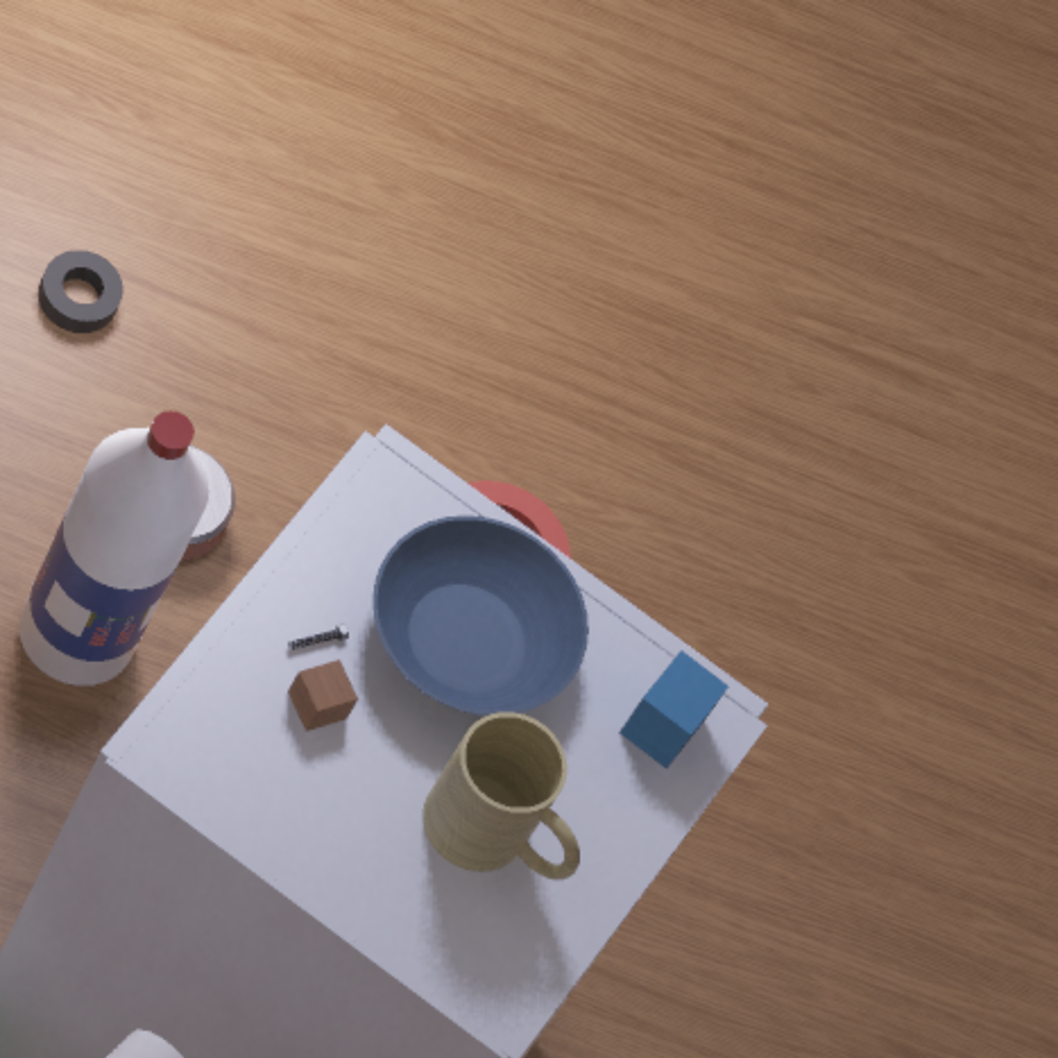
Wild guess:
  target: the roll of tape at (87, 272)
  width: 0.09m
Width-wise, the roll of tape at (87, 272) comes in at 0.06m.
